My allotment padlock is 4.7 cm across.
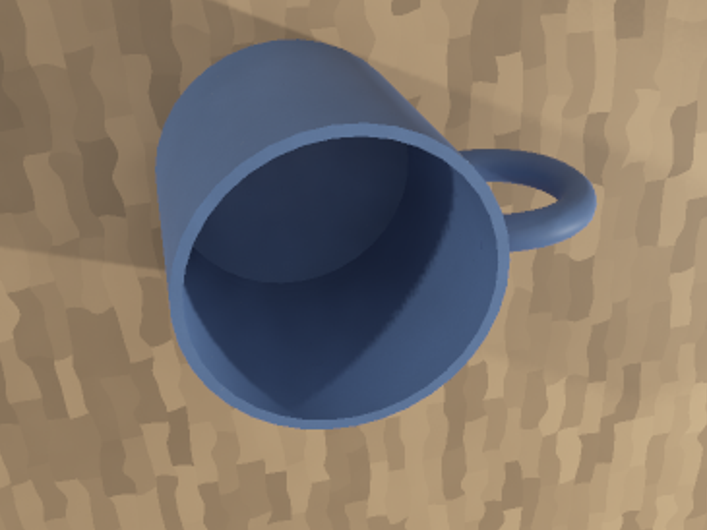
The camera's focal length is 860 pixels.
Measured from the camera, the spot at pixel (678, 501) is 38.8 cm away.
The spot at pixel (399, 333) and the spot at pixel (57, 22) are 12.9 cm apart.
